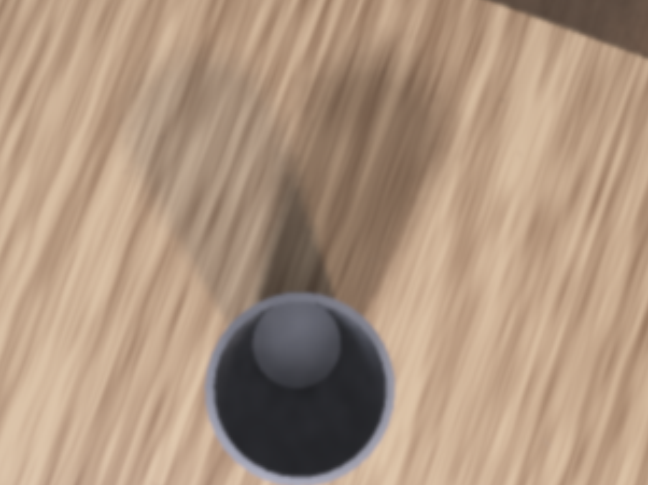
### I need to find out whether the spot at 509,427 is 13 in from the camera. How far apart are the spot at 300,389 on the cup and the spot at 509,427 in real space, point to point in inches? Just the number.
3.9

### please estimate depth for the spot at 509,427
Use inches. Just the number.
16.8

